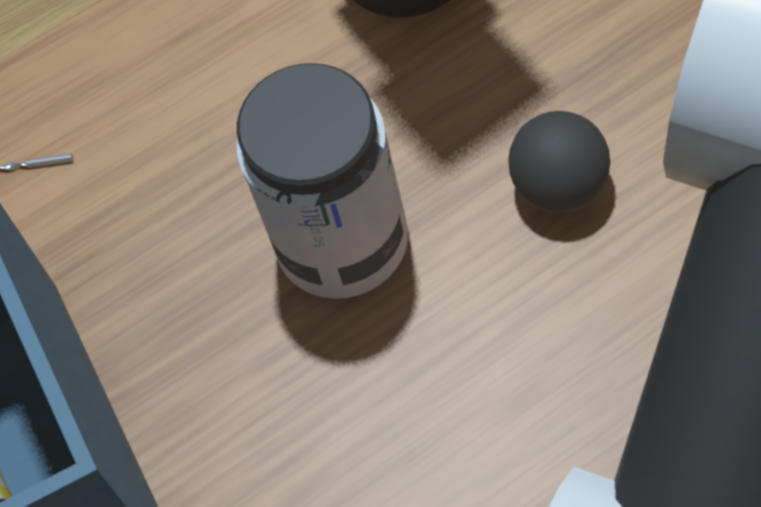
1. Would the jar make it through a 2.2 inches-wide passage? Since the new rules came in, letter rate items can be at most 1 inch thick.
Nope
